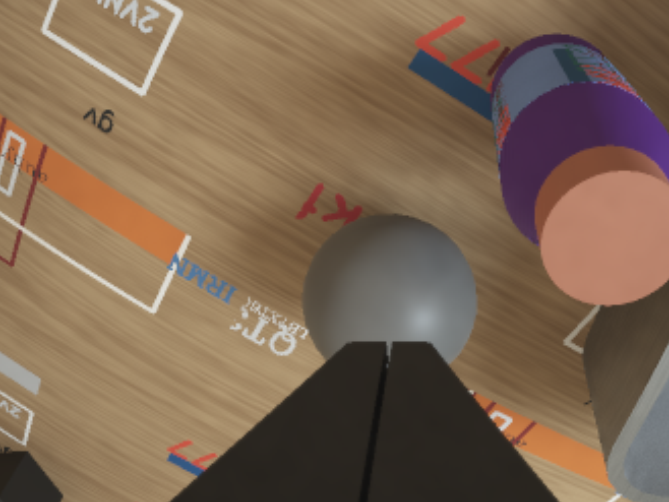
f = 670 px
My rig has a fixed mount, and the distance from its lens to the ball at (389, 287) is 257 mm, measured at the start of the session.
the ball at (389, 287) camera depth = 257 mm
